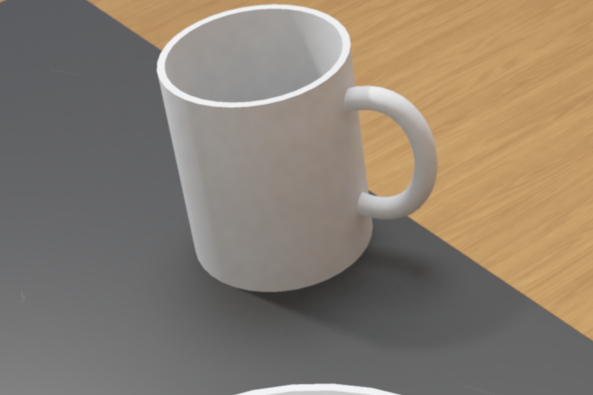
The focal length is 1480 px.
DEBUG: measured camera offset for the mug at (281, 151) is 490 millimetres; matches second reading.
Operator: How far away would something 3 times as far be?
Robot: That would be 1470 millimetres.
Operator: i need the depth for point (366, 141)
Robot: The depth is 1578 millimetres.
